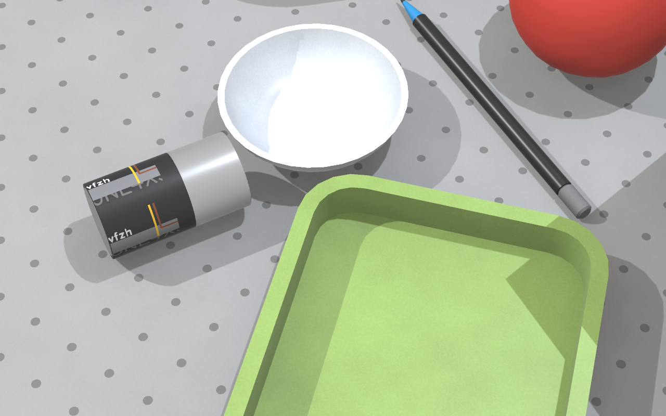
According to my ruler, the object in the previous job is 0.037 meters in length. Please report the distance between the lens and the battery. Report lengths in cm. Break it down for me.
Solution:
Physical size ≈ 6.3 cm
Edge pixels: (95, 222), (242, 165)
Size in the image = √((242 − 95)² + (222 − 165)²) = 158 px
Focal length ≈ 1190 px
Depth = focal length × physical size ÷ size in the image = 1190 × 6.3 ÷ 158 = 47.4 cm
